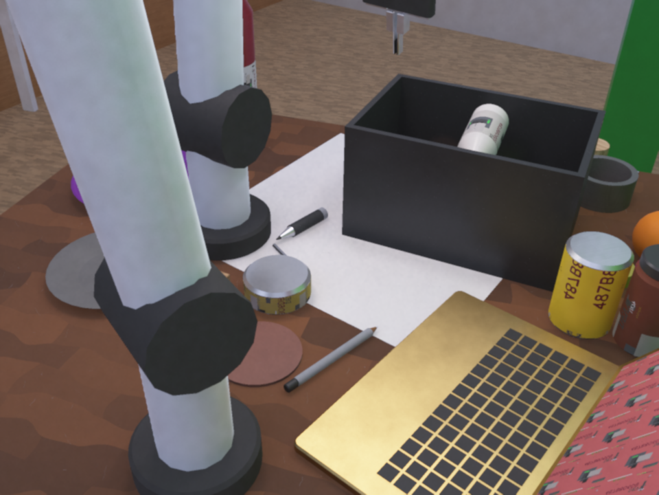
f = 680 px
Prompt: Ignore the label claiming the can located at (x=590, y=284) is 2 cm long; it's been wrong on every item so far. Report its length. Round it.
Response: 13 cm.

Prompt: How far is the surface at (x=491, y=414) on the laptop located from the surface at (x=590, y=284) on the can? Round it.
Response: 19 cm.

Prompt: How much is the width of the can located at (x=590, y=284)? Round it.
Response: 7 cm.

